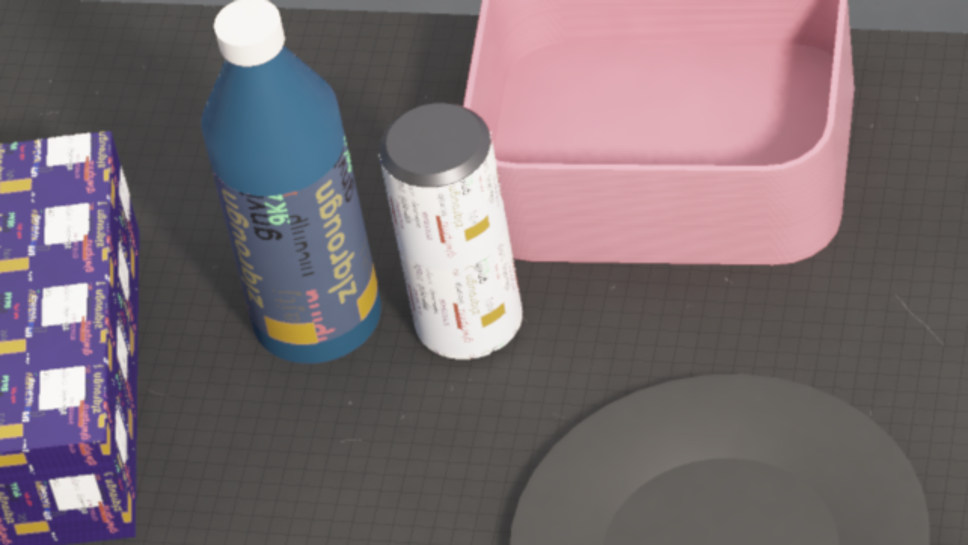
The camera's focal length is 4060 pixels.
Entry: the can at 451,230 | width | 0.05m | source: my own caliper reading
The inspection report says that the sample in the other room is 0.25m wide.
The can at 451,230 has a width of 0.05m.
